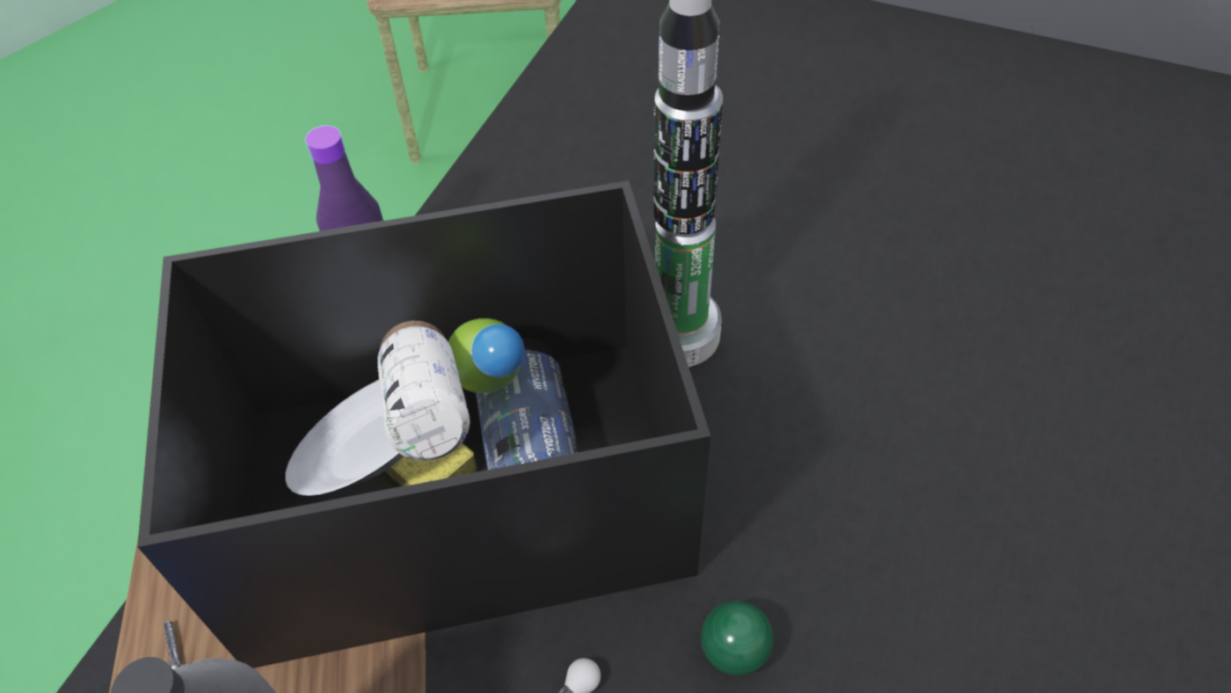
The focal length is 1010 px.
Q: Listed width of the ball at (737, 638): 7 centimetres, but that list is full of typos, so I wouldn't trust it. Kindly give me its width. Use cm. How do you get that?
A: Distance ≈ 77.9 cm
Opposite edges: (701, 638), (772, 638)
Span in the image = 772 - 701 = 71 px
Physical span = distance * span in the image / focal length = 77.9 * 71 / 1010 = 5.5 cm
